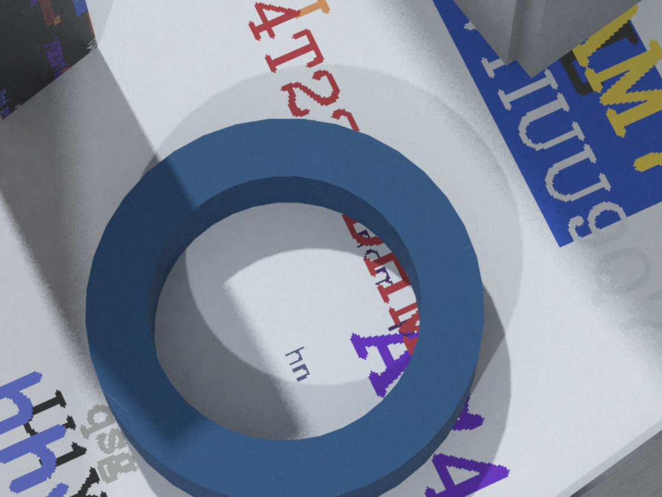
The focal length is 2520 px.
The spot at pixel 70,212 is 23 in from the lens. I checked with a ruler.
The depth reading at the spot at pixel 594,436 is 22.3 in.
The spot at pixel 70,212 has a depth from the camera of 23 in.
